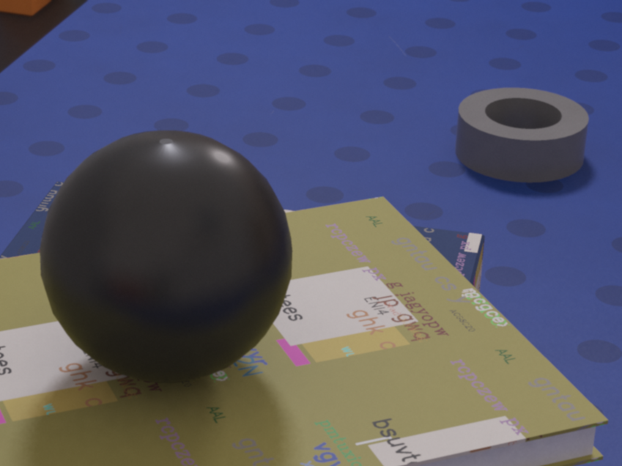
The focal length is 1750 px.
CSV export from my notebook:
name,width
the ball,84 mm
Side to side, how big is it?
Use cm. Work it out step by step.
True span ≈ 8.4 cm, as given
There's nothing to calculate: the width is 8.4 cm.
